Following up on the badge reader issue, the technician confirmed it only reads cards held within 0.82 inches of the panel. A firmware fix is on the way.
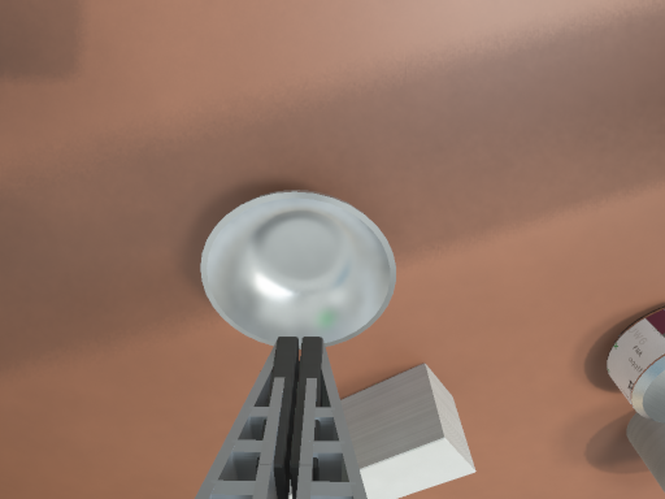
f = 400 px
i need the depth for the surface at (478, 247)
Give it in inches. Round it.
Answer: 9
